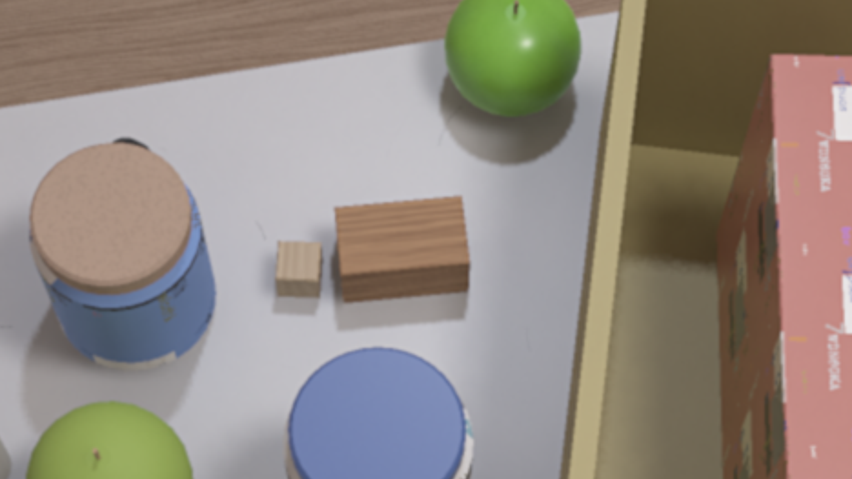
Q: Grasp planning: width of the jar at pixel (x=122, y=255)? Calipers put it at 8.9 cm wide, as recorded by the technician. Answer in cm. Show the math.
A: Physical span = 8.9 cm, as given
No estimate is needed, so the answer is 8.9 cm.
